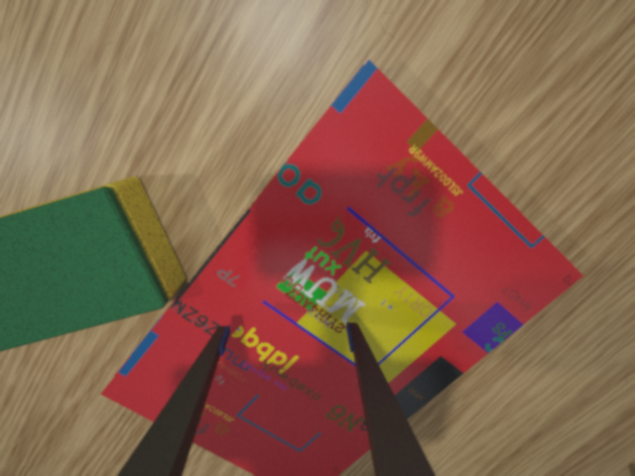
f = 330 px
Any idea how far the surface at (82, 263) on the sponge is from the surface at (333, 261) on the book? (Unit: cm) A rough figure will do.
Estimated: 11 cm.

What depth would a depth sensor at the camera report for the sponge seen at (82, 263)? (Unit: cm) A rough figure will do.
15 cm or so.

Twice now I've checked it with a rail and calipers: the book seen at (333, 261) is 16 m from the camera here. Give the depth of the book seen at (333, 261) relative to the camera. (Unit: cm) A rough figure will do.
About 16 cm, going by the photo. Is 16 m a typo?

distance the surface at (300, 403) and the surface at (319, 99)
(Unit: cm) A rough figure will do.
Looks like 17 cm.

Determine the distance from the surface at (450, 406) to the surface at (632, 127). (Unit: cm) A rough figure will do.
The distance is about 19 cm.

